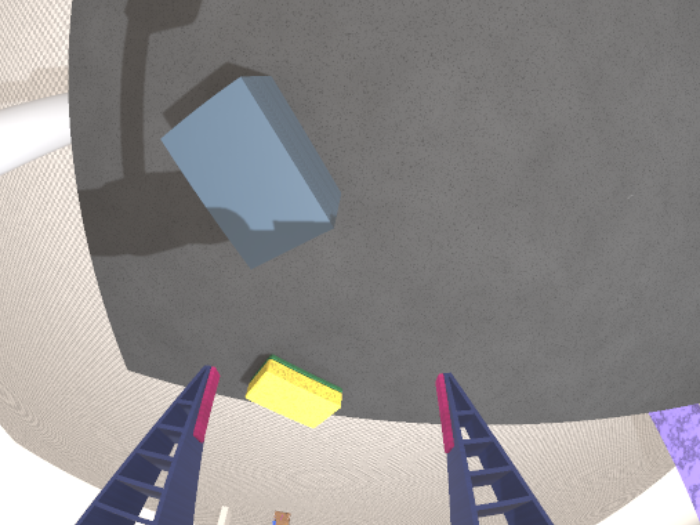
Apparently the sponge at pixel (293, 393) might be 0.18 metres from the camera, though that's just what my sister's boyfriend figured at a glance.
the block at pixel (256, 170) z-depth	0.184 metres.
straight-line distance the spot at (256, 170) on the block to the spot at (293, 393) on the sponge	0.236 metres.
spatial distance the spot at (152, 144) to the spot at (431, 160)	0.218 metres.
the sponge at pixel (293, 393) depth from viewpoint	0.332 metres.
